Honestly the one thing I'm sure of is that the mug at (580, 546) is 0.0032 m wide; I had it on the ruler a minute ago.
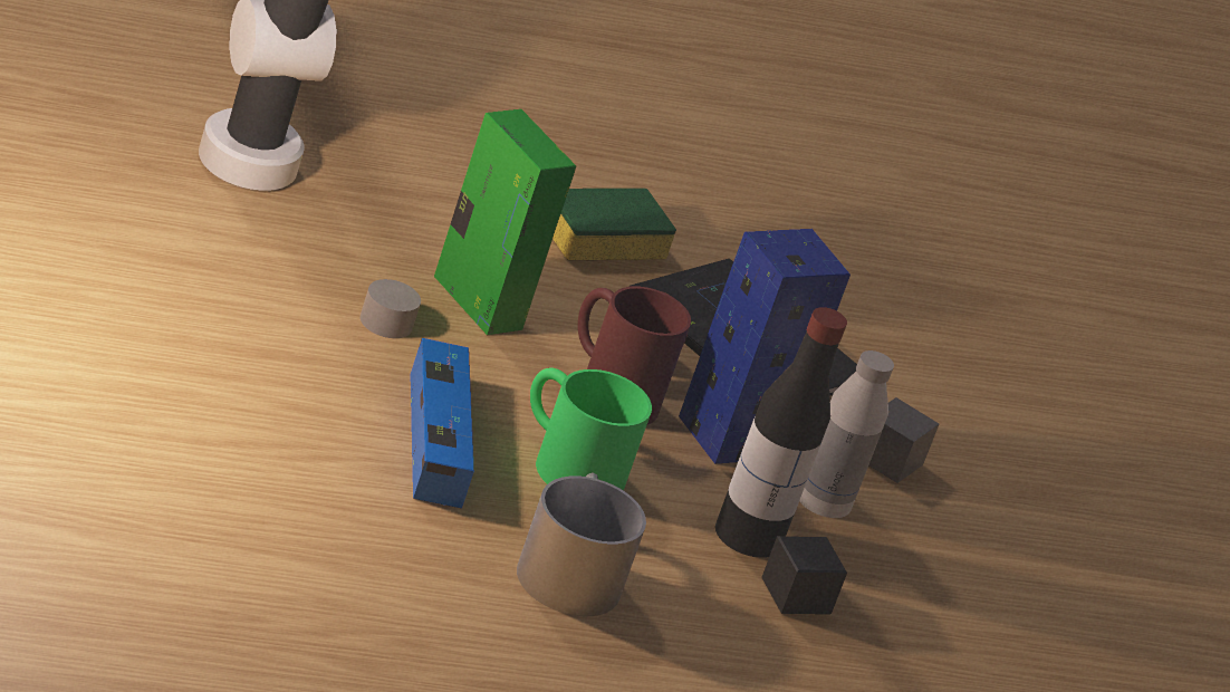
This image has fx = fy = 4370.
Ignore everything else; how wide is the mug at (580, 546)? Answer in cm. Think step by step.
0.0032 m can't be right, so I'll go by the picture.
Distance ≈ 356.7 cm
Edges: (531, 526), (632, 562)
Apparent span = √((632 - 531)² + (562 - 526)²) = 107 px
Physical span = distance × apparent span / focal length = 356.7 × 107 / 4370 = 8.7 cm
